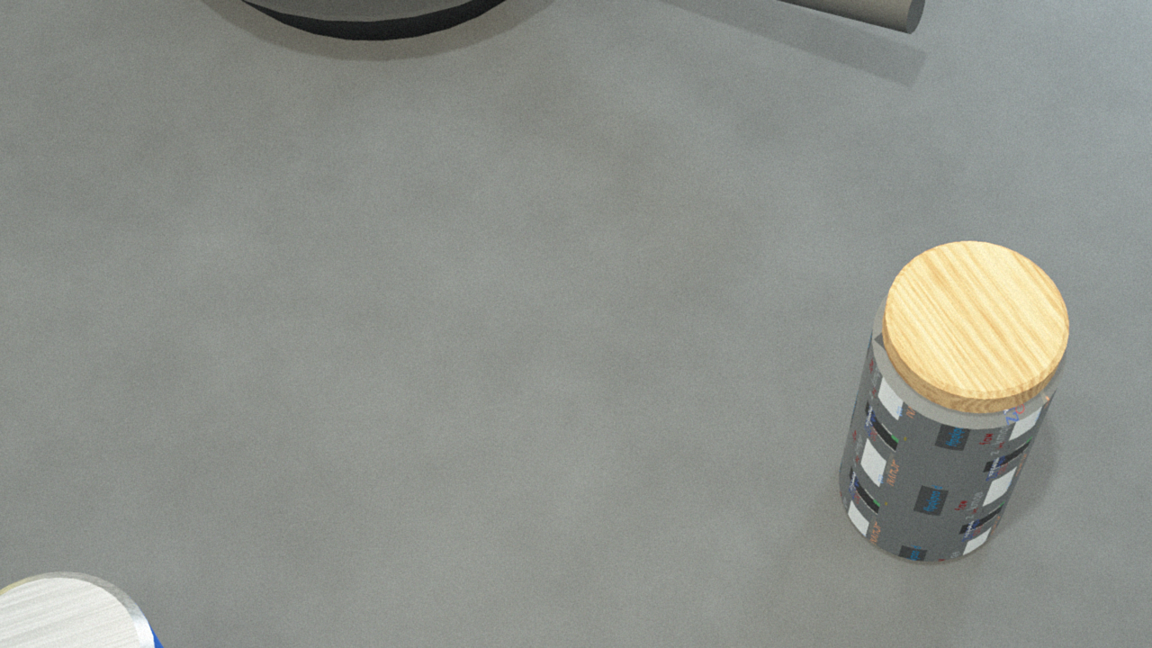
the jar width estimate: 7 cm.
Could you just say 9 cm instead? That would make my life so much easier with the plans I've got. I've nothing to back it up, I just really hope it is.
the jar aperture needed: 7 cm.
